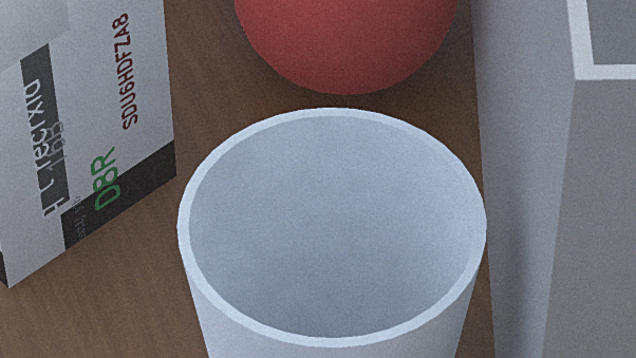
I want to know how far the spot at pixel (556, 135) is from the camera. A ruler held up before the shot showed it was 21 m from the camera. I think there's been a mix-up: it looks like 21 inches, not 21 m.
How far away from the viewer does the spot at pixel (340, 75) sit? Around 29.7 inches
